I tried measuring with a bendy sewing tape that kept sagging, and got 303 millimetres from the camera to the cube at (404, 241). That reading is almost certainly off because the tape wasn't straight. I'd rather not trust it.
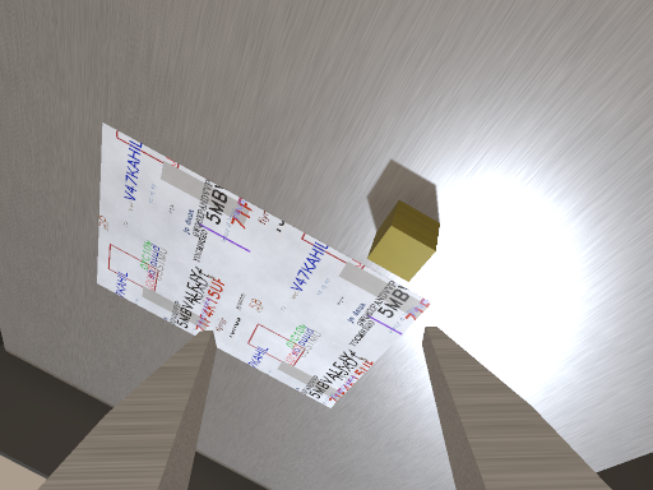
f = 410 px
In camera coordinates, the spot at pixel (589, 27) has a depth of 197 millimetres.
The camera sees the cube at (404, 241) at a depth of 261 millimetres.
